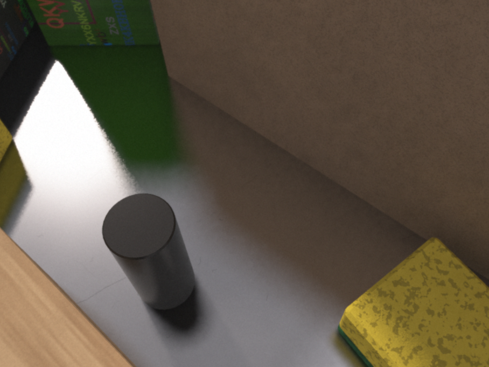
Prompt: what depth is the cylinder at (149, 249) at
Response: ~7.9 inches

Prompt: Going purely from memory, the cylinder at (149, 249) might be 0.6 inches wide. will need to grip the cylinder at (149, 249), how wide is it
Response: ~1.1 inches

